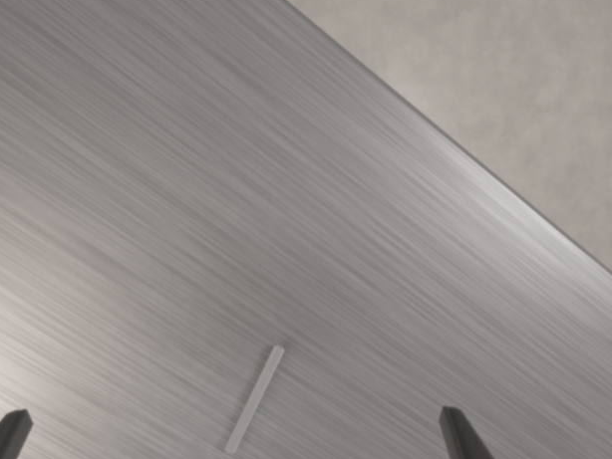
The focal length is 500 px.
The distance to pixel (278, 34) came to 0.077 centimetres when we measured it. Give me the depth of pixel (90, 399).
18.3 centimetres.
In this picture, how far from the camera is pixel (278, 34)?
Roughly 17.1 centimetres. The 0.077 centimetres figure must have the wrong number or unit.
